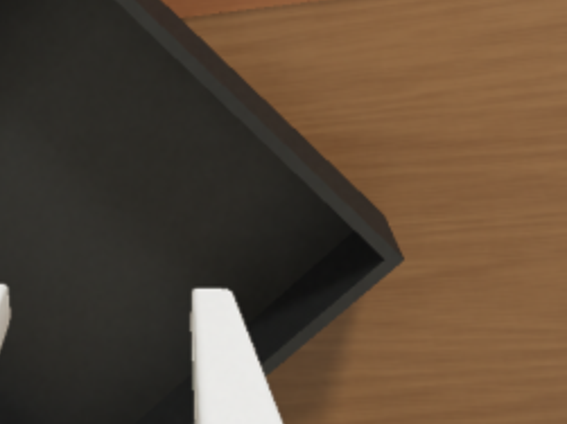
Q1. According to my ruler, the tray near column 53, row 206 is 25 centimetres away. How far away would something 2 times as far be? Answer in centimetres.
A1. That comes to 50 cm.

